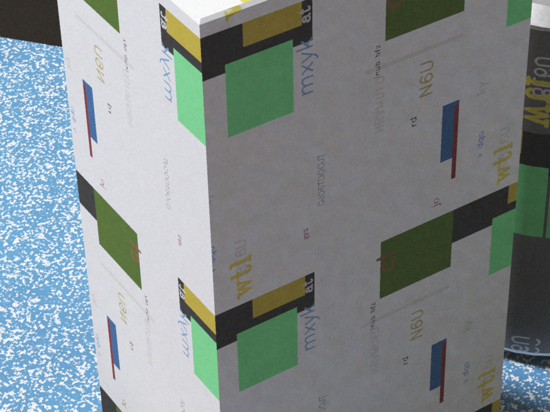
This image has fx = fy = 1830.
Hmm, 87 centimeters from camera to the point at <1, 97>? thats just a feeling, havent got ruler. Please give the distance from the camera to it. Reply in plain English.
Roughly 65.4 centimeters from the viewpoint.
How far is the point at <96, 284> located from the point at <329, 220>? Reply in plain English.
I'd say 8.2 centimeters.
